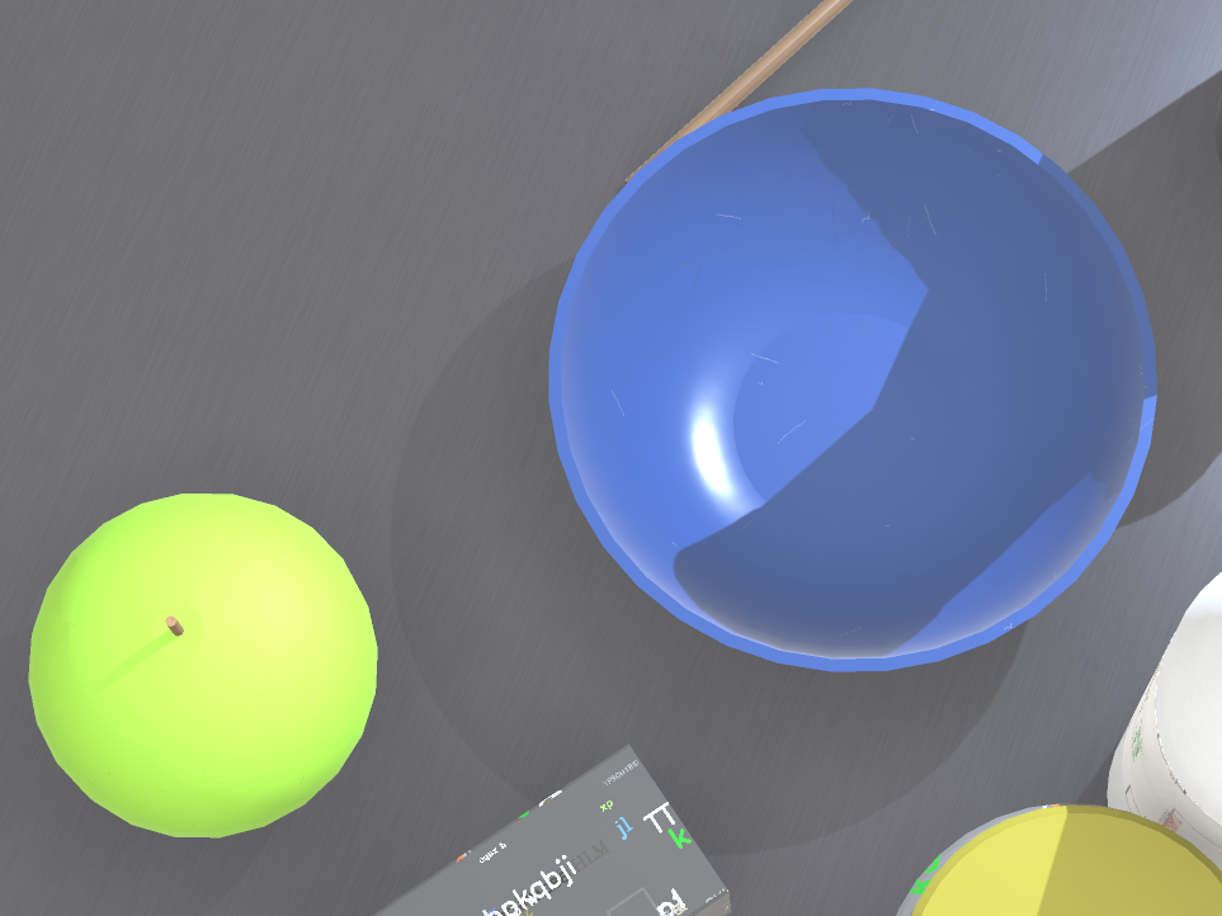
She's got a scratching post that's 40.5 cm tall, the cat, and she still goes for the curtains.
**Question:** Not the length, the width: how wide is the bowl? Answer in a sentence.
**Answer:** The true width of the bowl is 14.4 cm.

